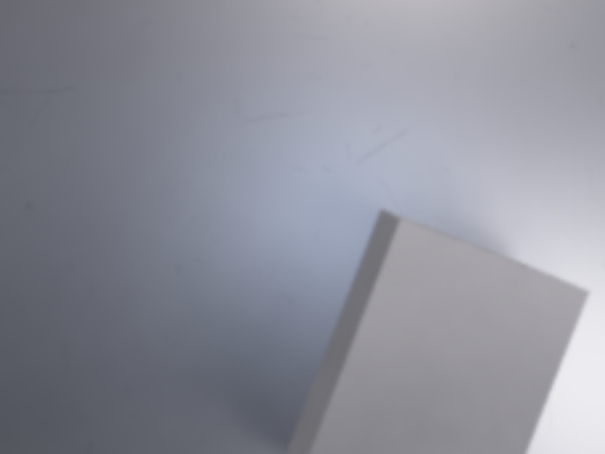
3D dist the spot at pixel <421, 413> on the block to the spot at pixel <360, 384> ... 1.6 cm
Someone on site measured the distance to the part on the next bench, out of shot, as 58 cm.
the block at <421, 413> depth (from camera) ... 13.7 cm
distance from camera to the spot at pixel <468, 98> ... 18.3 cm
